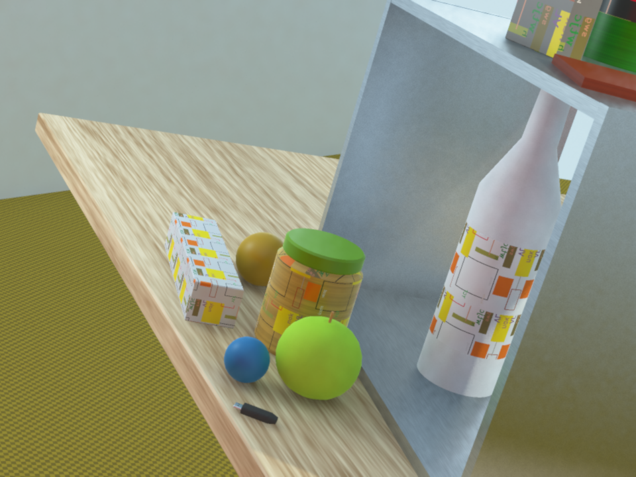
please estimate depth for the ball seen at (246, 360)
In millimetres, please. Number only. 973
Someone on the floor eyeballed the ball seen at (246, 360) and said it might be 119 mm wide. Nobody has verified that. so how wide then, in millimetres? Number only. 39
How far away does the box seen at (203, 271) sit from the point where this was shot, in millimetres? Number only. 1104
